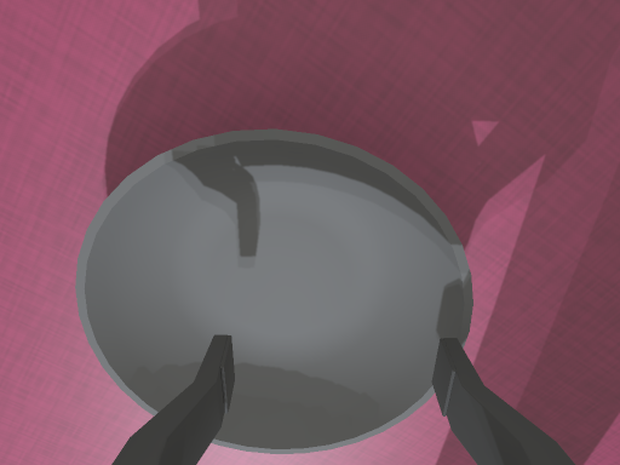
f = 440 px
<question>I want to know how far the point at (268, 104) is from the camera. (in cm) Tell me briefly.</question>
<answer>15 centimetres from the camera.</answer>
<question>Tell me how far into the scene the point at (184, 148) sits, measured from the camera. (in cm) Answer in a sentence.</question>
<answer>The point at (184, 148) sits about 12.5 centimetres away.</answer>
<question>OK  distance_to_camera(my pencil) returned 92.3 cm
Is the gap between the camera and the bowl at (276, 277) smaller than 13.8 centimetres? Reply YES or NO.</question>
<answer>NO</answer>
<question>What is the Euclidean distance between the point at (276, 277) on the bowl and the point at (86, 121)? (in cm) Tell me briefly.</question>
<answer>roughly 8.9 centimetres</answer>
